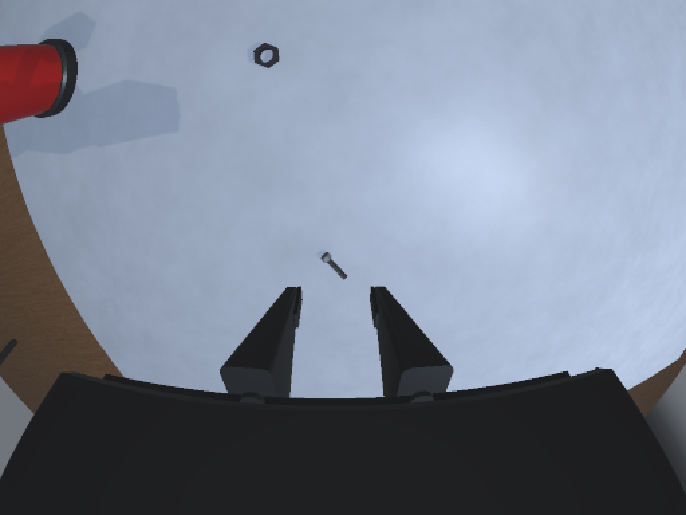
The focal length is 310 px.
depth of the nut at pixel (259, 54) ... 21 cm
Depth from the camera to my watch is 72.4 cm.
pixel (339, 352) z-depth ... 38.1 cm
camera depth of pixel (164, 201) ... 27.5 cm
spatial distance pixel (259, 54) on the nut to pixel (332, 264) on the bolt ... 20.9 cm
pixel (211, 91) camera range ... 22.7 cm
